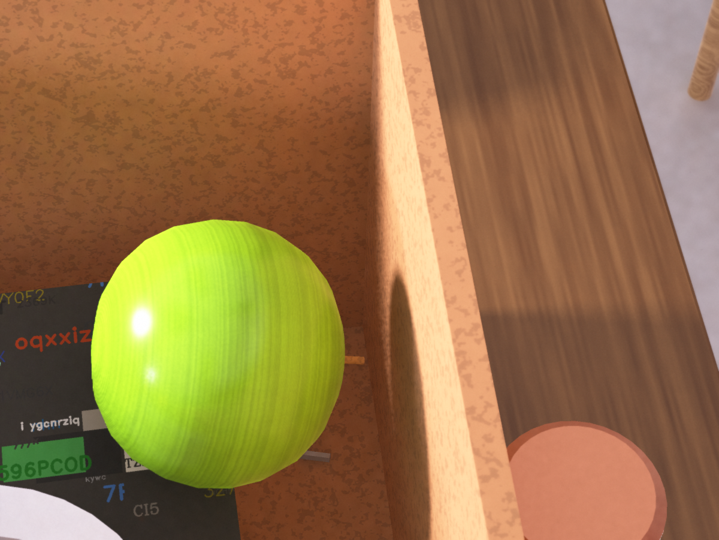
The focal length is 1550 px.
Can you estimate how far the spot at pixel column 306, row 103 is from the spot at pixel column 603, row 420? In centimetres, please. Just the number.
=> 19.2
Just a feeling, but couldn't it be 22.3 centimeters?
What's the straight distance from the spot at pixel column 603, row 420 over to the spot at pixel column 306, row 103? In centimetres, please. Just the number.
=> 19.2
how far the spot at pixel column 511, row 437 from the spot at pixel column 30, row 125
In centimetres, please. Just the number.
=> 23
